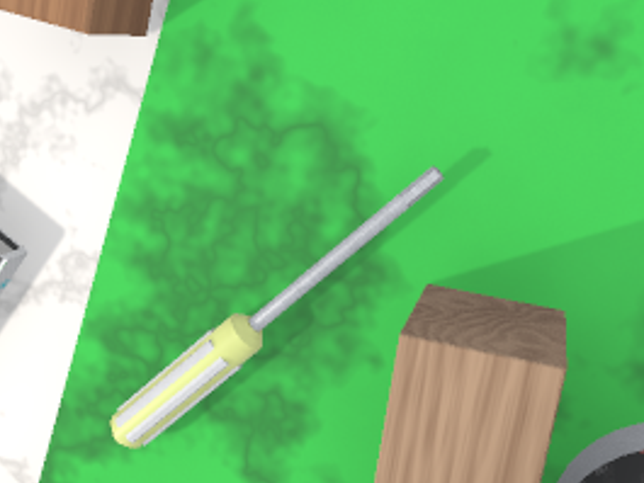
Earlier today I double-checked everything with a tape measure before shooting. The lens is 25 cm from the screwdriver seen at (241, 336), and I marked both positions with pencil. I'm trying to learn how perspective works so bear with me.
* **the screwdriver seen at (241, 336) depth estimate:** 25 cm
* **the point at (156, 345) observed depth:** 27 cm
